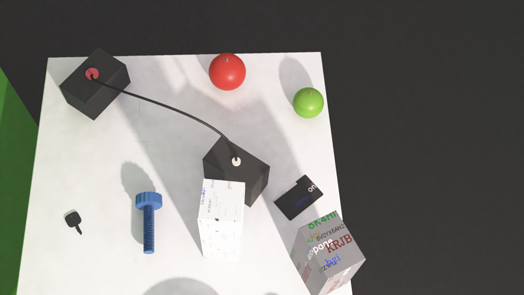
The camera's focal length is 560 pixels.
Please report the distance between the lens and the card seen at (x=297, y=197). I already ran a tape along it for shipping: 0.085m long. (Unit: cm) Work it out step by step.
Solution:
Actual size ≈ 8.5 cm (from the question)
Edge pixels: (280, 210), (314, 184)
Size in the image = √((314 − 280)² + (210 − 184)²) = 43 px
Depth = focal length × actual size ÷ size in the image = 560 × 8.5 ÷ 43 = 110.7 cm
